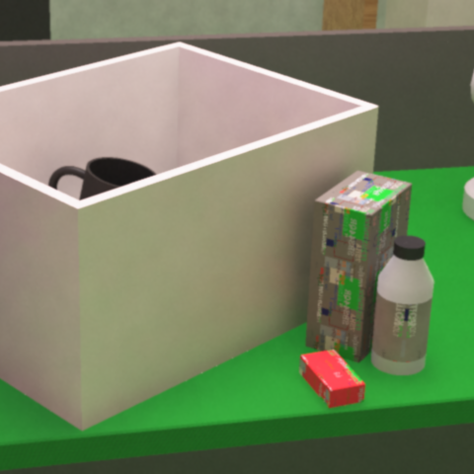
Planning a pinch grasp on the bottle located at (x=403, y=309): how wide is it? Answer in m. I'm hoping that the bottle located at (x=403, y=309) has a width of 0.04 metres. 0.05
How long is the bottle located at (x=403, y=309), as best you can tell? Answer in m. 0.14
